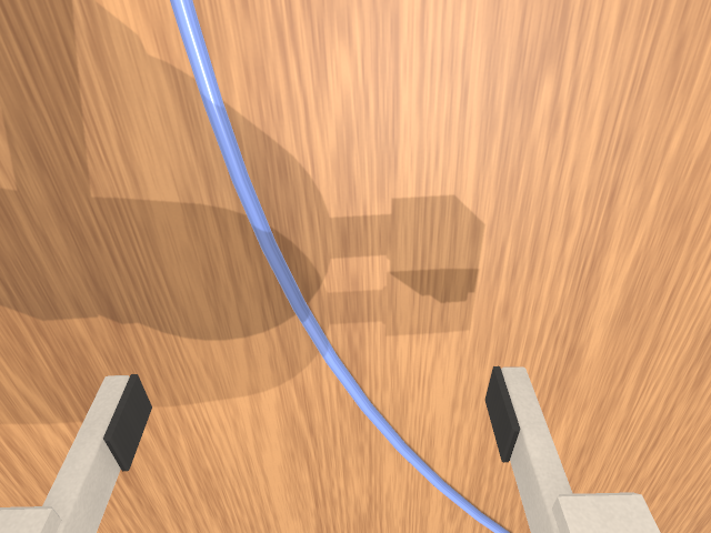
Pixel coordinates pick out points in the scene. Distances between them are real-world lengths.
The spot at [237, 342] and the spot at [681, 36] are 15 cm apart.
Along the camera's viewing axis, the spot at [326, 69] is 11 cm out.
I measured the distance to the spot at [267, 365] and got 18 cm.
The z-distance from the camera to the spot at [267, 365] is 18 cm.
